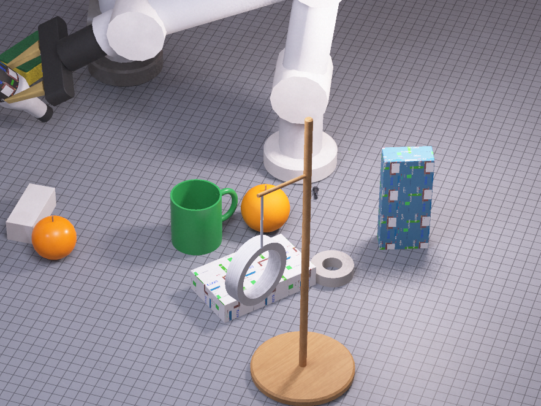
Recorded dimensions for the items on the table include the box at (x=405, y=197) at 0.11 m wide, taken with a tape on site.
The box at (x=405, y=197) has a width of 0.11 m.
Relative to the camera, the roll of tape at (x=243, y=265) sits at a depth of 3.8 m.
